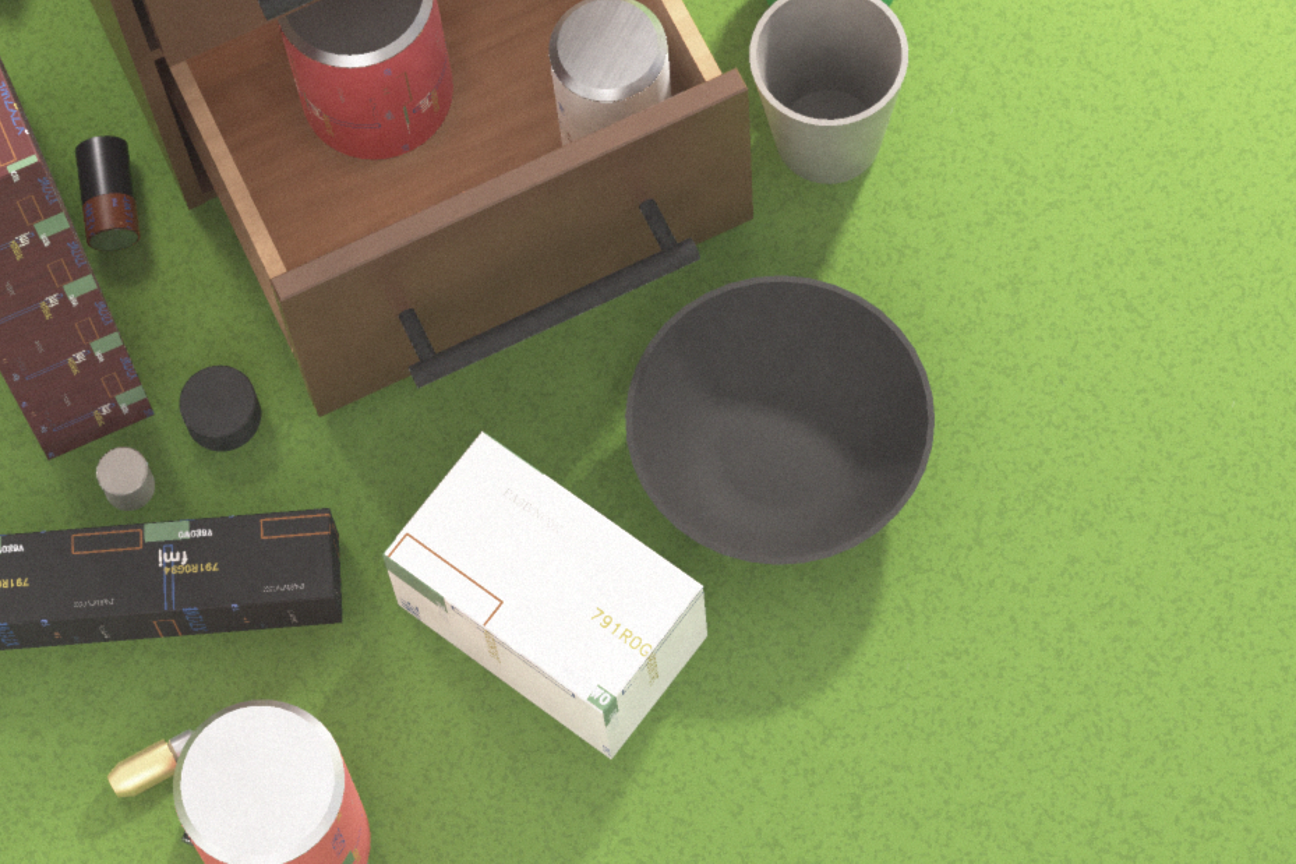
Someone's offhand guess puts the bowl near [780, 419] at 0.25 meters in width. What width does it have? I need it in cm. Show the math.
Distance ≈ 174.6 cm
Edge pixels: (674, 525), (885, 314)
Span in the image = √((885 − 674)² + (525 − 314)²) = 298 px
Focal length ≈ 3810 px
Actual span = distance × span in the image / focal length = 174.6 × 298 / 3810 = 13.7 cm
